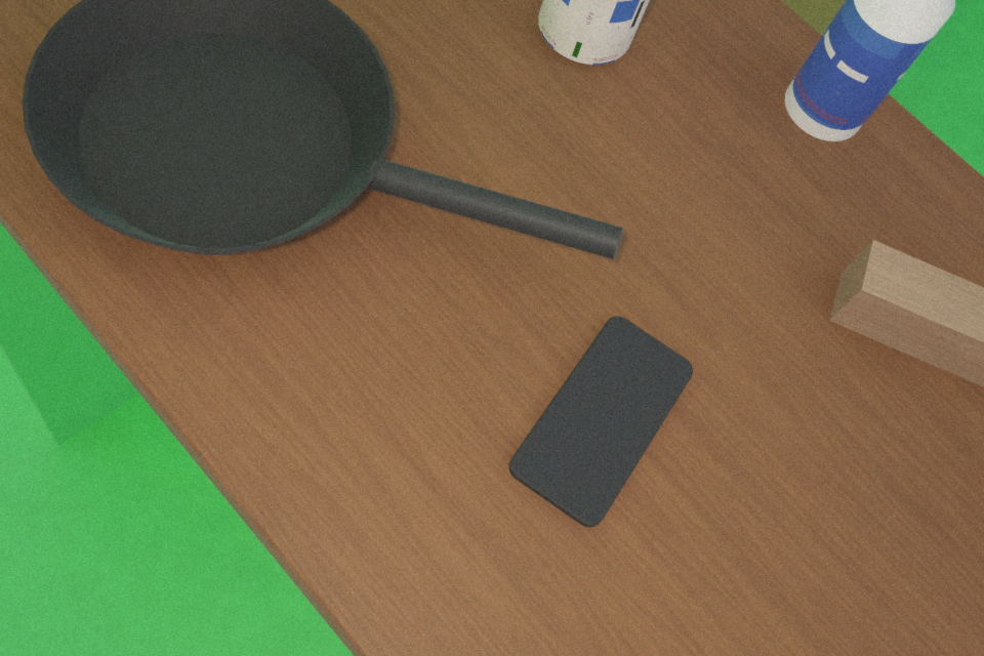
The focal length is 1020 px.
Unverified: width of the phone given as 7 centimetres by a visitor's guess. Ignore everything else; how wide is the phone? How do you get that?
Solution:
Depth ≈ 66.8 cm
Edges: (558, 391), (645, 449)
Size in the image = √((645 - 558)² + (449 - 391)²) = 105 px
True size = depth · size in the image / focal length = 66.8 · 105 / 1020 = 6.9 cm
